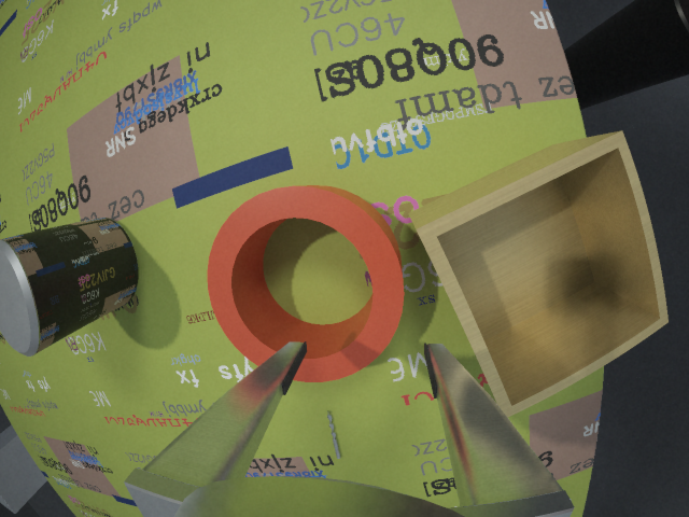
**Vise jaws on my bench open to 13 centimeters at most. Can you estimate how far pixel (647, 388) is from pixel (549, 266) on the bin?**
~123.3 centimeters

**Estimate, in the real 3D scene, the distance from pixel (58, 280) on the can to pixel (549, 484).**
~24.2 centimeters

